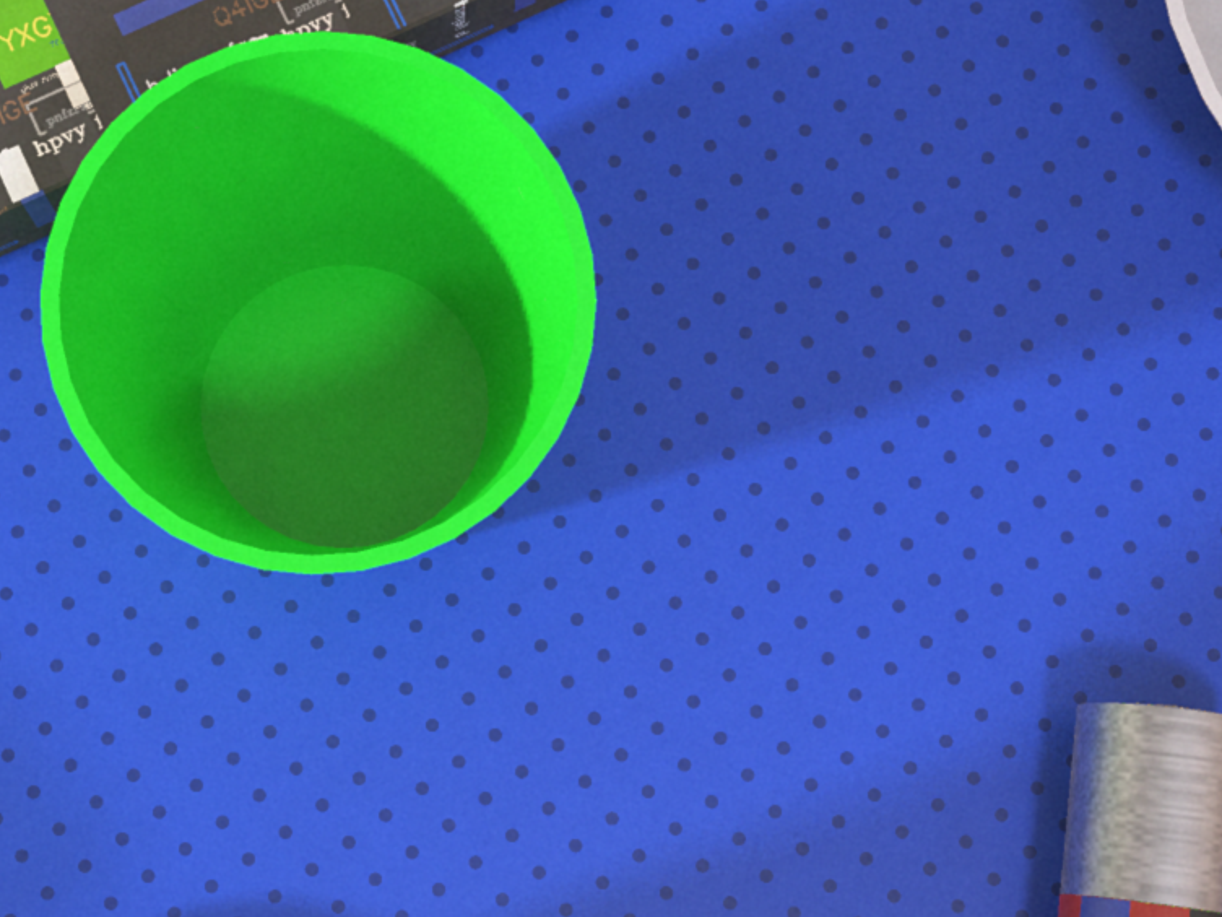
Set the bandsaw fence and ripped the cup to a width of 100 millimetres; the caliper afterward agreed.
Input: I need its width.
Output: 100 millimetres
